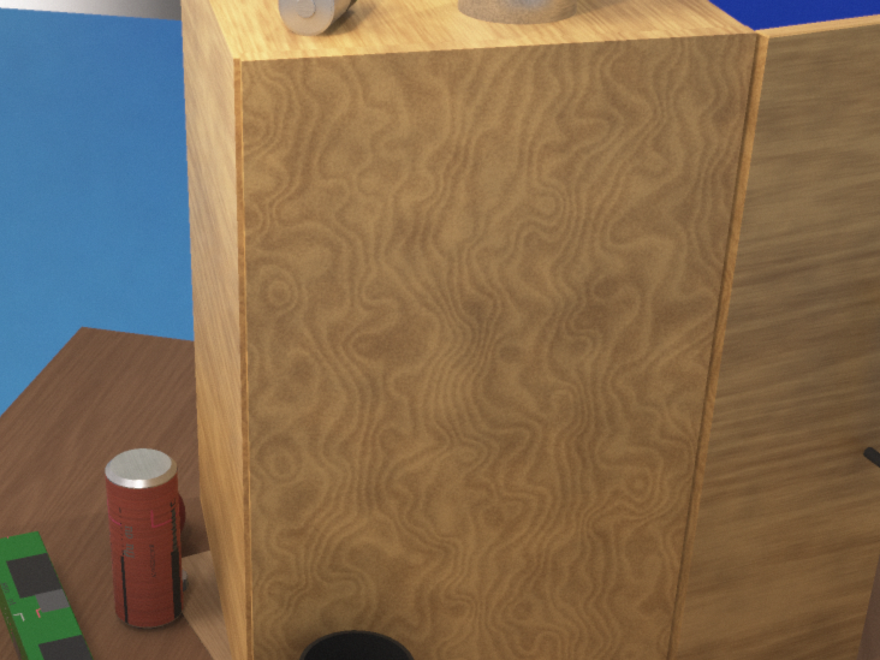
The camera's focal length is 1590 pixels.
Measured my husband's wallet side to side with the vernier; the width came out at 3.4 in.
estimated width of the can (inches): 2
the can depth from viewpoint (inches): 46
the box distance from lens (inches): 45.7
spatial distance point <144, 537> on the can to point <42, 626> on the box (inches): 3.9
